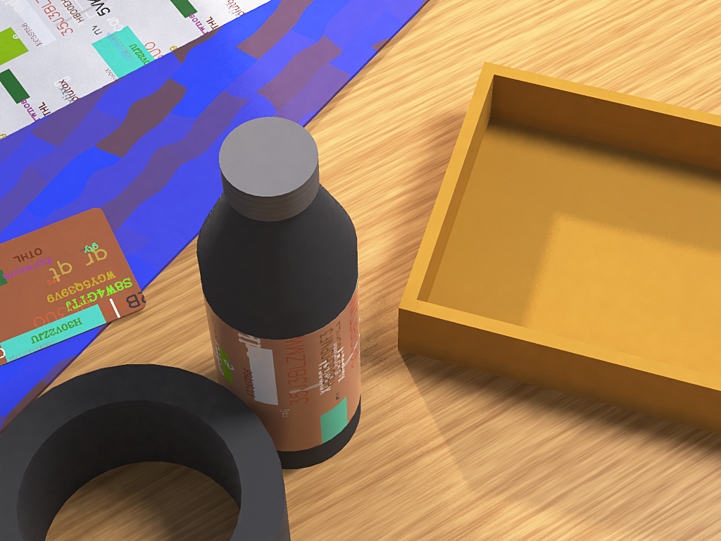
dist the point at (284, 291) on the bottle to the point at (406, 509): 5 inches
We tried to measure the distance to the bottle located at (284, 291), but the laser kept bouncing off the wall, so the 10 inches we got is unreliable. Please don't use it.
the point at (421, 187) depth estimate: 27.2 inches
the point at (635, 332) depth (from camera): 25.5 inches
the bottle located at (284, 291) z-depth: 20.6 inches
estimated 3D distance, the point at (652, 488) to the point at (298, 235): 7.3 inches
